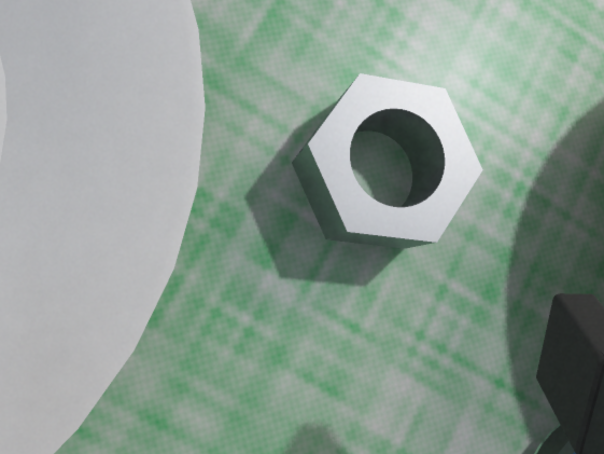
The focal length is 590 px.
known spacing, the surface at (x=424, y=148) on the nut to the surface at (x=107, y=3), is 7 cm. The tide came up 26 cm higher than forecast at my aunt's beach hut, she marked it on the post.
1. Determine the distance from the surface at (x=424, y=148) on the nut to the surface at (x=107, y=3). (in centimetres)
7 centimeters.
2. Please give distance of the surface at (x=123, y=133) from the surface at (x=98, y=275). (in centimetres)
2.7 centimeters.
